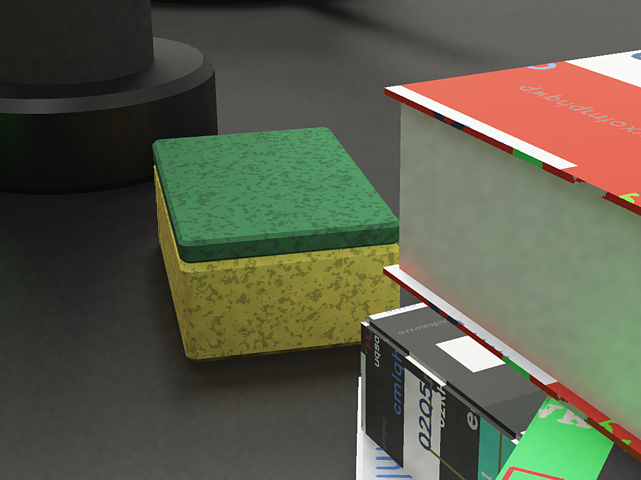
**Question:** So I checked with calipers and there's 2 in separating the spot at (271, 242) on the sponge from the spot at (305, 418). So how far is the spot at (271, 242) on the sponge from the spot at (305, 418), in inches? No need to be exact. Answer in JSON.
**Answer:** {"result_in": 2}

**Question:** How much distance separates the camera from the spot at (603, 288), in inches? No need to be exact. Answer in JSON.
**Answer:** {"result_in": 6}

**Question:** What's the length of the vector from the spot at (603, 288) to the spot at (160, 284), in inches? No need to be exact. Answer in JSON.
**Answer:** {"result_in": 10}

